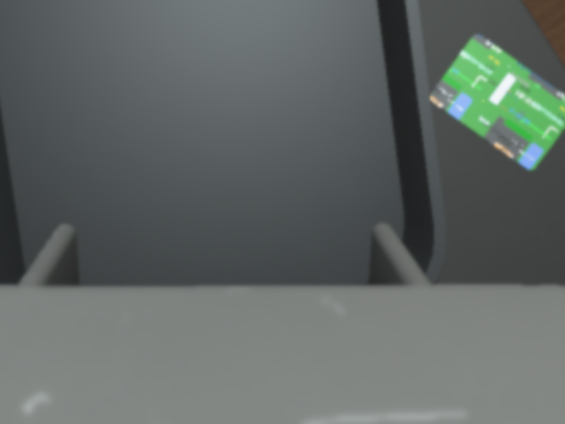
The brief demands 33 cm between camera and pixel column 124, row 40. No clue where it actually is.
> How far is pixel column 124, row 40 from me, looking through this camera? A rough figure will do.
approximately 45 cm
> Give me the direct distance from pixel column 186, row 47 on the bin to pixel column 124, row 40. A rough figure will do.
approximately 4 cm
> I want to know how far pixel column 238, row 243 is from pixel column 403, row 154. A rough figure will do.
approximately 12 cm
